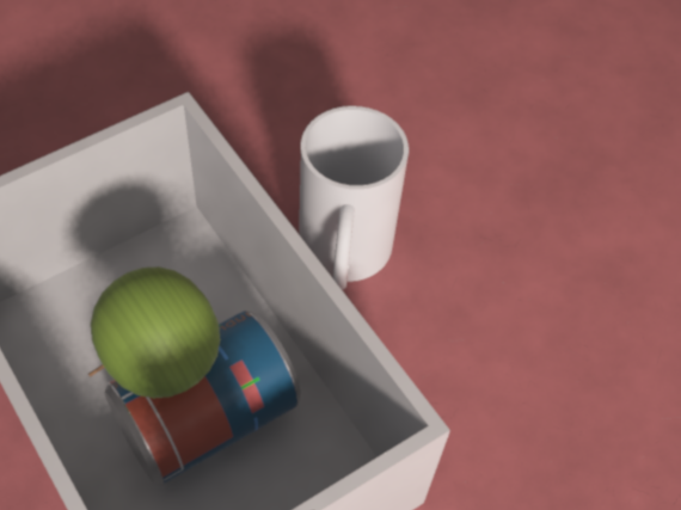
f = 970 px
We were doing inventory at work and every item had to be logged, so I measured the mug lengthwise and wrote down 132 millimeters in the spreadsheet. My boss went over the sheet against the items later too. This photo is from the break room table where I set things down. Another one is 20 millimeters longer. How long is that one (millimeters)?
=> 152 millimeters.
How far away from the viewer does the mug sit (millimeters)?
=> 656 millimeters.
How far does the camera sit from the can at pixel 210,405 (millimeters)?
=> 600 millimeters.
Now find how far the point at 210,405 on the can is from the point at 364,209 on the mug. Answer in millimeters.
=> 170 millimeters.
